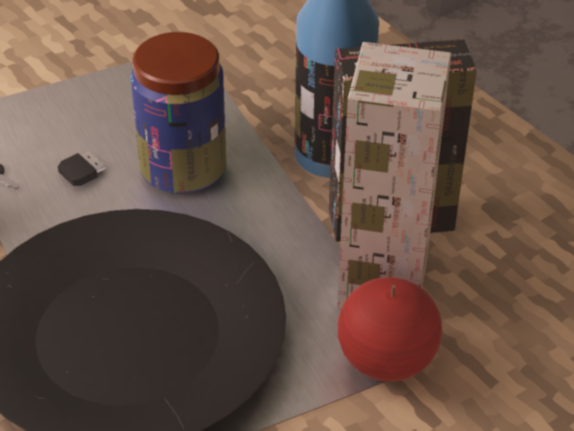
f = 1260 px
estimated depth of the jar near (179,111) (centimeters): 103
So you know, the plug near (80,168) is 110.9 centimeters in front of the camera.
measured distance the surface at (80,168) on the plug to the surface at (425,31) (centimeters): 175.9
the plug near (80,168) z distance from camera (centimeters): 110.9
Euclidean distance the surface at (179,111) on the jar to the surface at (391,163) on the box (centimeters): 21.9
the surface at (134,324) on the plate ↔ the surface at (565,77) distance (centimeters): 184.2
